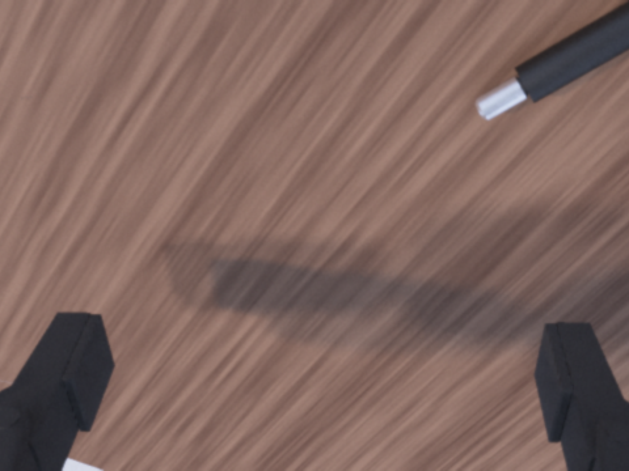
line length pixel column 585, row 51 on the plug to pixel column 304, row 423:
139 mm.
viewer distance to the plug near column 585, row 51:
153 mm.
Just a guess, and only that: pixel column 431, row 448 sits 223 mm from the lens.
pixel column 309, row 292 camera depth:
202 mm.
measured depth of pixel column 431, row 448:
243 mm.
